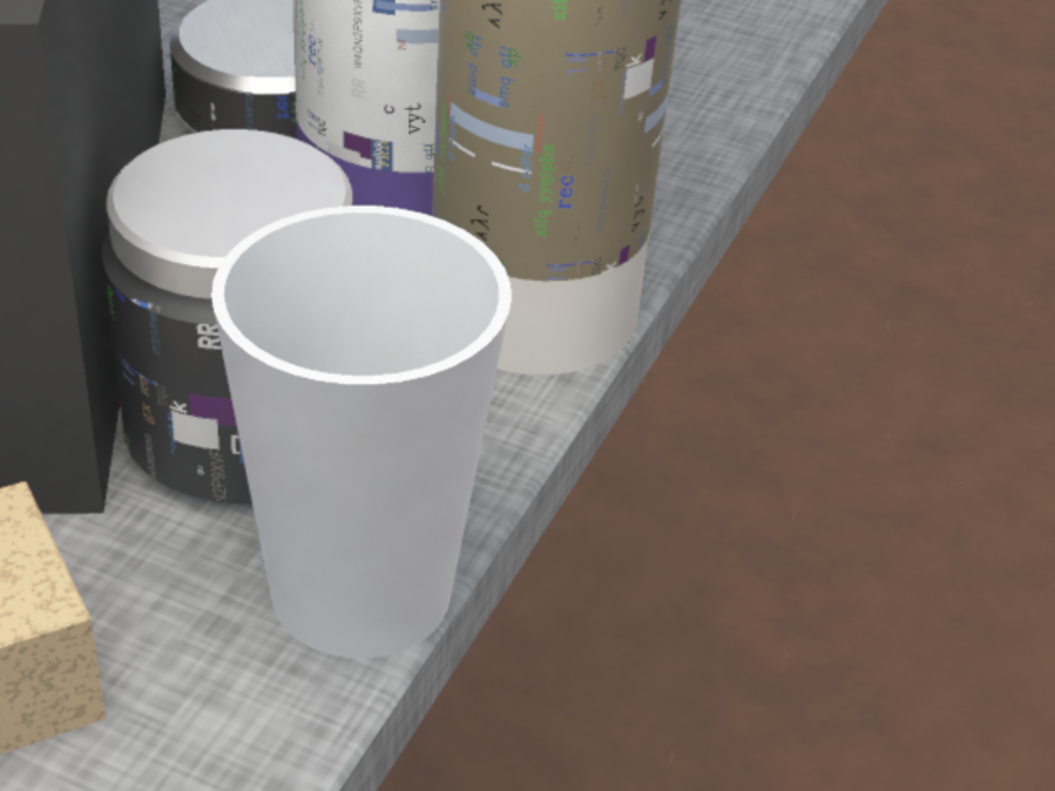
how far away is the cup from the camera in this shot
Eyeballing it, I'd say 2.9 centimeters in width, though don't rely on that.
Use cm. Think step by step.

Real size ≈ 6.7 cm
Edges: (243, 453), (488, 406)
Size in the image = √((488 - 243)² + (453 - 406)²) = 249 px
Focal length ≈ 1760 px
Depth = focal length × real size / size in the image = 1760 × 6.7 / 249 = 47.4 cm
